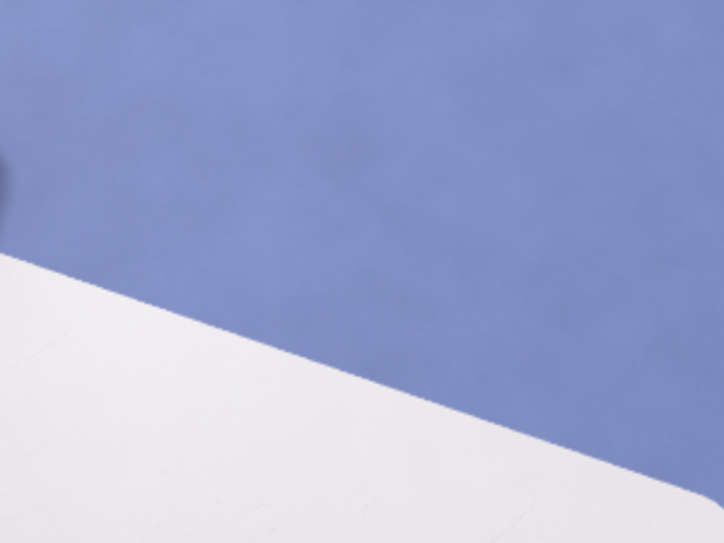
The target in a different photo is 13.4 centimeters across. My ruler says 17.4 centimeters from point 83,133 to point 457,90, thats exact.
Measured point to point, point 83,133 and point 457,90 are 17.4 centimeters apart.
